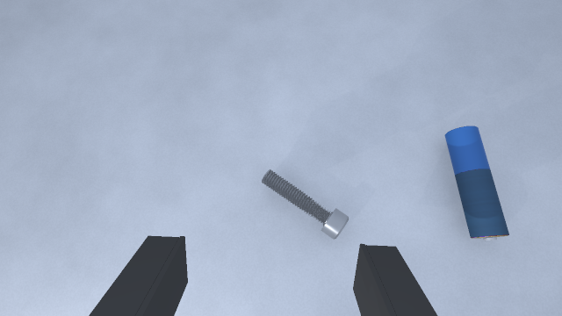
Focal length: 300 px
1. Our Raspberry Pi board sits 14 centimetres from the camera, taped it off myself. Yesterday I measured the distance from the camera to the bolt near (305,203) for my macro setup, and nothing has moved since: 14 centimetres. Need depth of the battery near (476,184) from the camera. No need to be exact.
That's 13 centimetres.
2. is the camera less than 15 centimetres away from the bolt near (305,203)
Yes.
